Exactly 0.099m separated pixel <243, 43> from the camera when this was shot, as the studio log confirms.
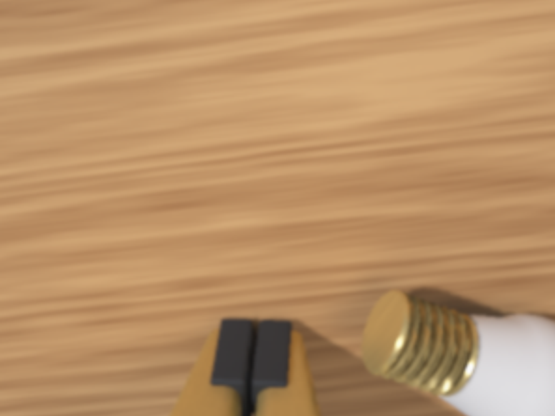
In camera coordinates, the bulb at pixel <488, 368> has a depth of 0.113m.
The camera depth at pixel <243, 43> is 0.099m.
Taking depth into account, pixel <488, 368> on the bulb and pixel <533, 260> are 0.021m apart.
